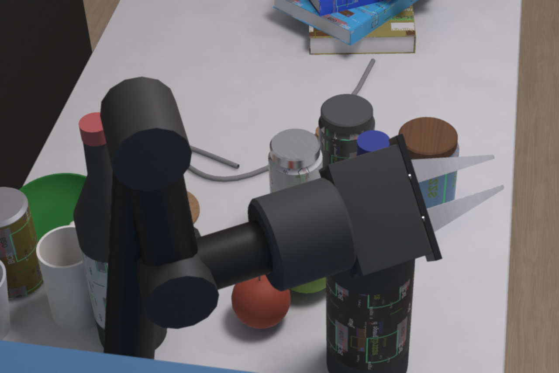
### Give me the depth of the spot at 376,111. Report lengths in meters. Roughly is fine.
Around 1.54 m.

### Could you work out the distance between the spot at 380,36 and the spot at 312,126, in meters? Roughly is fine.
Around 0.19 m.

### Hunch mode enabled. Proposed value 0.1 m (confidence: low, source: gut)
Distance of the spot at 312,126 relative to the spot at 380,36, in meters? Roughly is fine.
Around 0.19 m.

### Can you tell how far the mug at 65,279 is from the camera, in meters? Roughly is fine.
Around 1.21 m.

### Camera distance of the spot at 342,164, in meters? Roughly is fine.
Around 0.85 m.

